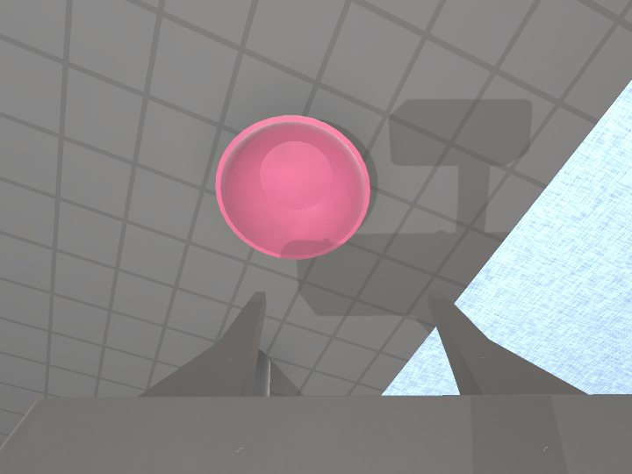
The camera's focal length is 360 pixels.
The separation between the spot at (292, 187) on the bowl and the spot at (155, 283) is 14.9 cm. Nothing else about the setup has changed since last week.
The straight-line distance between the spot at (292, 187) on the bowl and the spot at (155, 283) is 14.9 cm.
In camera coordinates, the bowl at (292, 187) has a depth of 25.5 cm.
